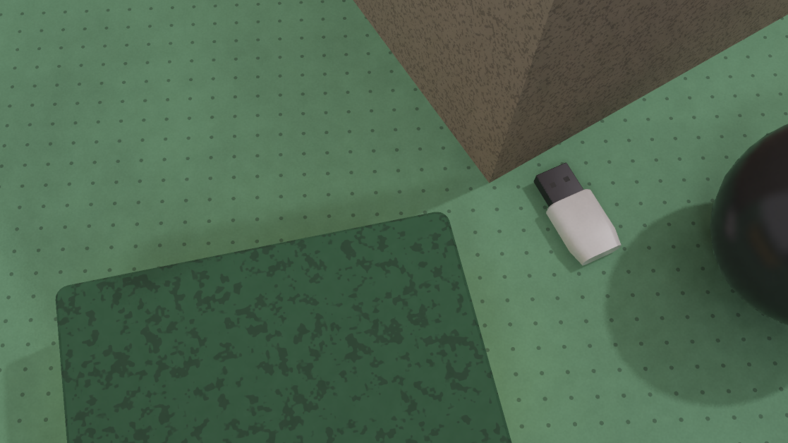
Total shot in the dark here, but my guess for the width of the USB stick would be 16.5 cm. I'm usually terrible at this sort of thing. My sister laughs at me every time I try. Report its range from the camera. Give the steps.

Actual size: about 1.7 cm
Edges: (554, 226), (596, 200)
Apparent size = sqrt((596 - 554)^2 + (226 - 200)^2) = 49 px
Focal length: about 720 px
Distance from the camera = focal length * actual size / apparent size = 720 * 1.7 / 49 = 25.0 cm
